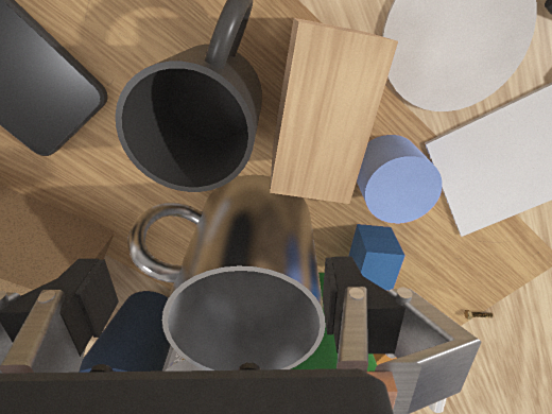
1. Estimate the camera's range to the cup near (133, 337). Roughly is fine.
28 centimeters.
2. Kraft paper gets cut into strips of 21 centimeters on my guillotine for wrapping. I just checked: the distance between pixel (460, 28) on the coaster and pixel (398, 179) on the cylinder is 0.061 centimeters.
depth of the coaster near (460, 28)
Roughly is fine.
Roughly 20 centimeters.
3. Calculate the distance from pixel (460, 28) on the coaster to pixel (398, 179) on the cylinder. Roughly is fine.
I think there's been a mix-up: it looks like 10 centimeters, not 0.061 centimeters.
